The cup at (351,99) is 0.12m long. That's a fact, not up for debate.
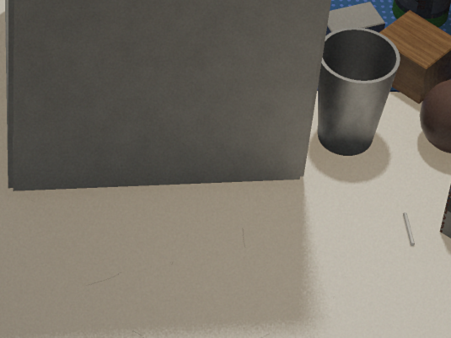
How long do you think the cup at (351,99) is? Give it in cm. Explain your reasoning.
Actual size = 12.0 cm (as stated)
Answer: 12.0 cm
